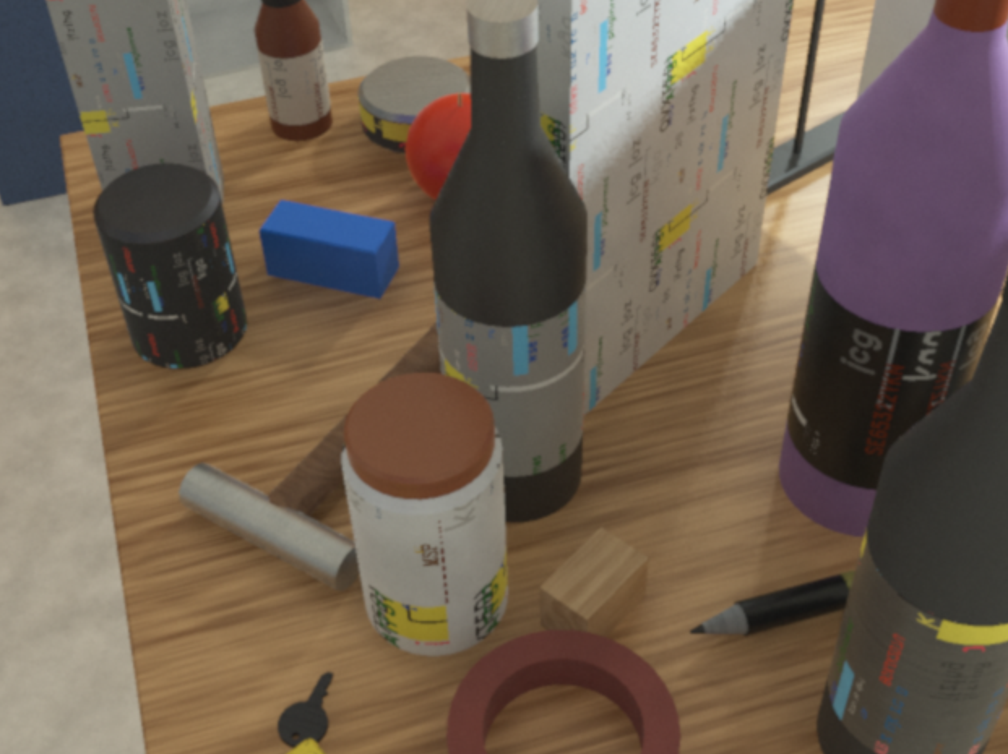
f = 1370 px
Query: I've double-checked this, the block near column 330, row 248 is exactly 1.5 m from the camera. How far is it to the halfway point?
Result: 0.75 m
